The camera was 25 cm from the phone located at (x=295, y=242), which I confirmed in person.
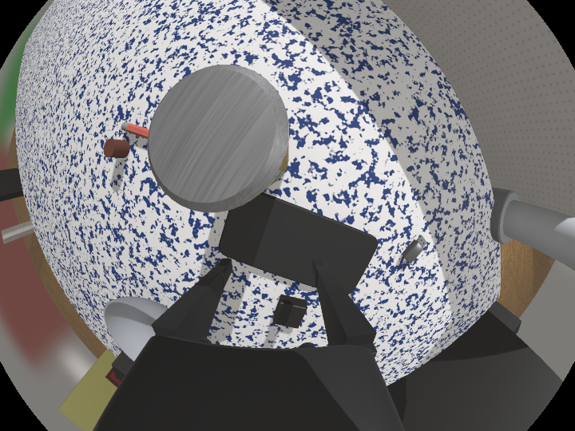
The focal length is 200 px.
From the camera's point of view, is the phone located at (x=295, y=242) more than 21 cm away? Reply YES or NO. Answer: YES.
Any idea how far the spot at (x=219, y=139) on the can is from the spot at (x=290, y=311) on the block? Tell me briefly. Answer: 25 cm
